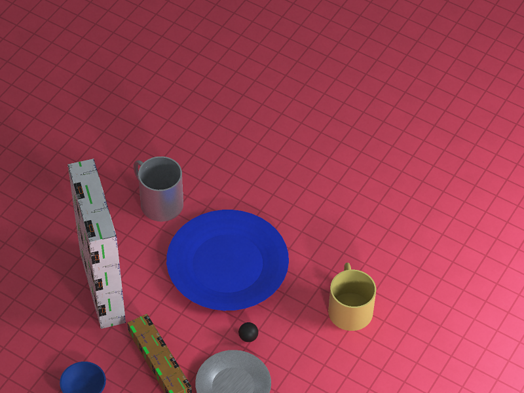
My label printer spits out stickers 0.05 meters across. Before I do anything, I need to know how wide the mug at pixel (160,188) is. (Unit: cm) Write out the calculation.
Distance ~ 314.1 cm
Edge pixels: (139, 193), (182, 184)
Apparent span = sqrt((182 - 139)**2 + (193 - 184)**2) = 44 px
Focal length ~ 1510 px
Physical span = distance * apparent span / focal length = 314.1 * 44 / 1510 = 9.2 cm
